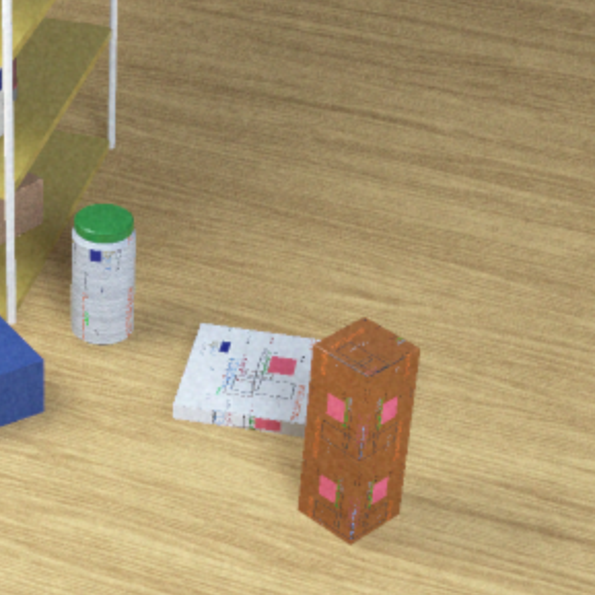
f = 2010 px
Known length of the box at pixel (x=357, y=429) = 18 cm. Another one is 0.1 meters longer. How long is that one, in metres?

0.28 meters

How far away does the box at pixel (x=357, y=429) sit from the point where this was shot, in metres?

1.55 meters

